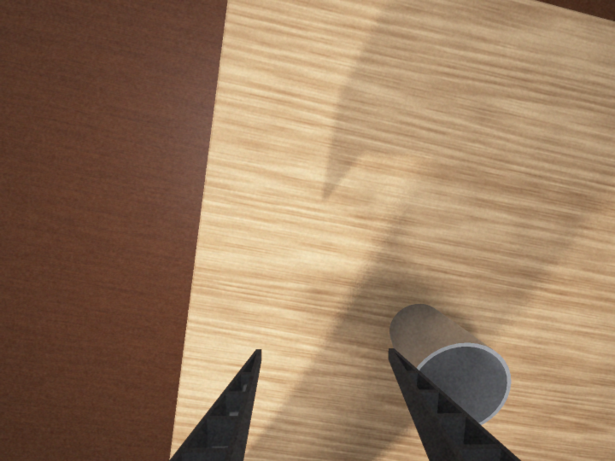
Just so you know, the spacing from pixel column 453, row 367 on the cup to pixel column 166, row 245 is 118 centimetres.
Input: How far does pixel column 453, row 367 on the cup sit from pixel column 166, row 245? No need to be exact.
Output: I get 118 centimetres.
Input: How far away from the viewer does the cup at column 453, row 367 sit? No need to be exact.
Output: 29 centimetres from the camera.
